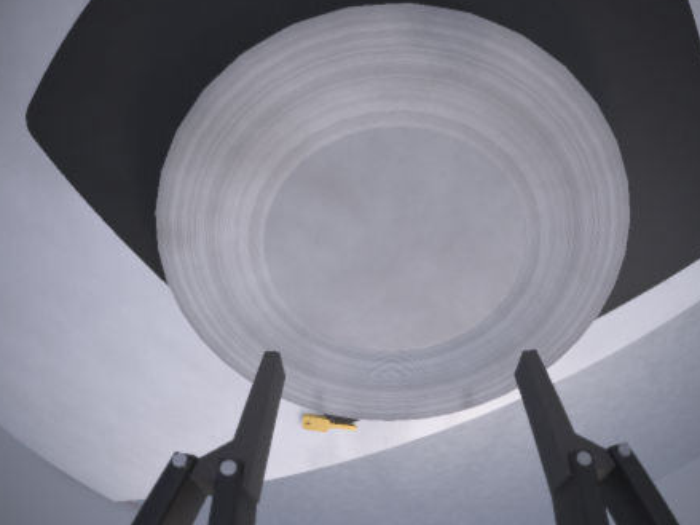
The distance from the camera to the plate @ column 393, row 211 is 7 inches.
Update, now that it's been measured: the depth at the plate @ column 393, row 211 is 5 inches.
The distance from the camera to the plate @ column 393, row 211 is 5 inches.
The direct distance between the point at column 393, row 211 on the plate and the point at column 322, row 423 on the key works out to 6 inches.
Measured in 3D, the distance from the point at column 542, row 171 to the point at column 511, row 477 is 78 inches.
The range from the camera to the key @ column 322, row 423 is 8 inches.
